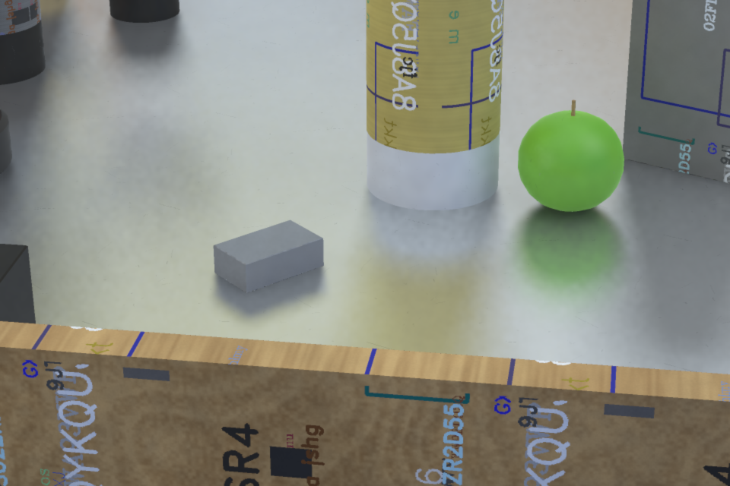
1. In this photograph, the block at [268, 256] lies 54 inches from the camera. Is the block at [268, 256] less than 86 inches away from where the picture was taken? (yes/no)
yes
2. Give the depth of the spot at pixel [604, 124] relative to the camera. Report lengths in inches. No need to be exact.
58
